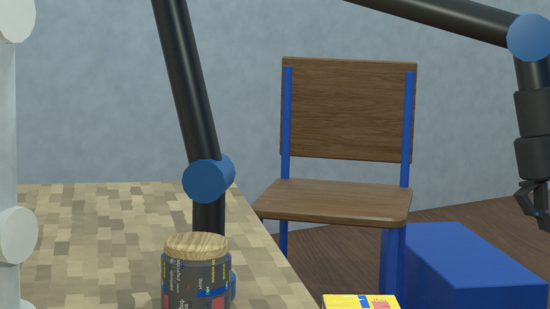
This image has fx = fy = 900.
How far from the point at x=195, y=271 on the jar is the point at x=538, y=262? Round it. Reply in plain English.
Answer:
Estimated: 109 inches.
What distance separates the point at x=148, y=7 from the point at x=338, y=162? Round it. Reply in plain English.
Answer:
Approximately 45 inches.
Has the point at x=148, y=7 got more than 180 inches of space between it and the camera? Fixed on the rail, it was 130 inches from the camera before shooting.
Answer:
Nope
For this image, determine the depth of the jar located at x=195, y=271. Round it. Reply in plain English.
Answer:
The camera is 42 inches from the jar located at x=195, y=271.
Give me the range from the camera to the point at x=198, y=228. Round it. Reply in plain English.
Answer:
The camera is 50 inches from the point at x=198, y=228.
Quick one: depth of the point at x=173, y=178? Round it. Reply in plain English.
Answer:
The camera is 137 inches from the point at x=173, y=178.
